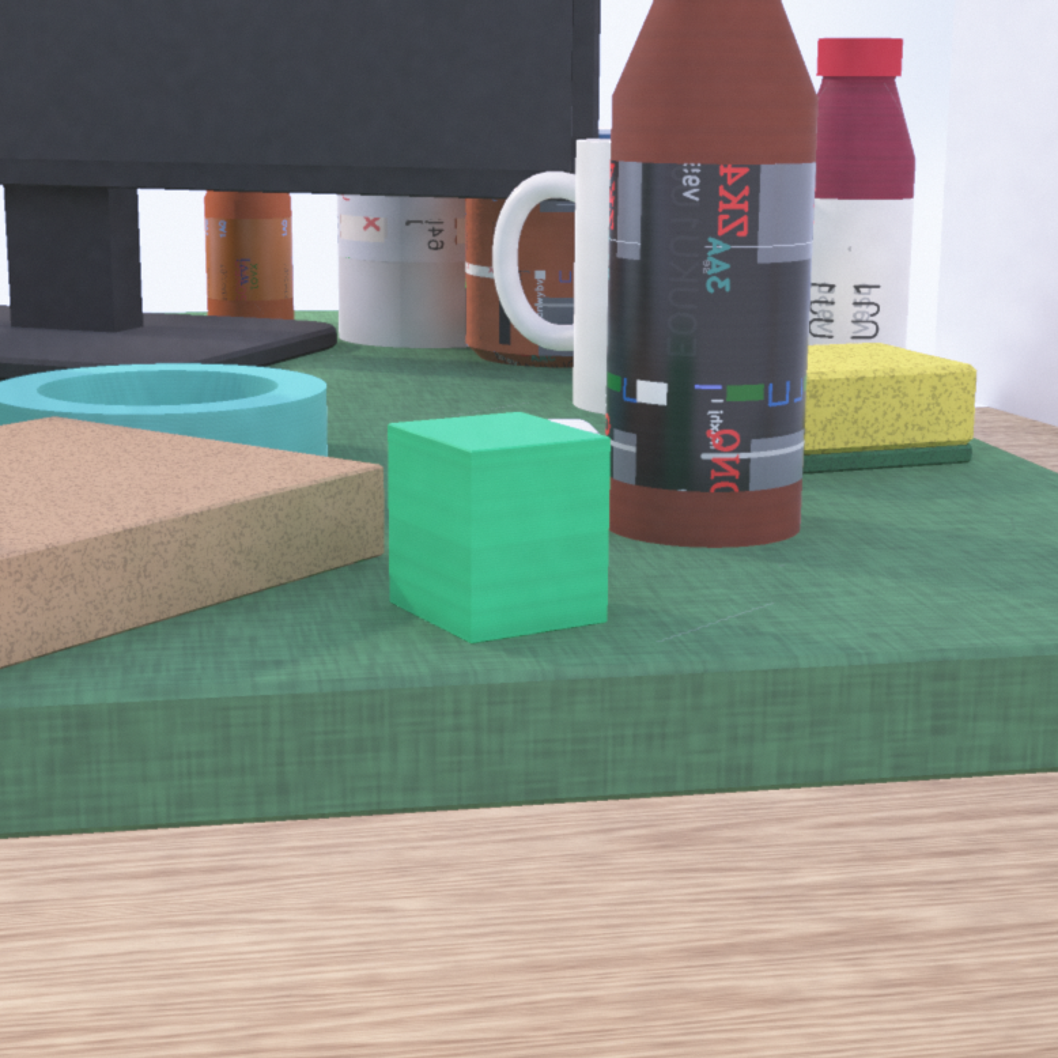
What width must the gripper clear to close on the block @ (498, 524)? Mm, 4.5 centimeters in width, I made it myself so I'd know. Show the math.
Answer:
Actual span ~ 4.5 cm (your figure)
No estimate is needed, so the answer is 4.5 cm.
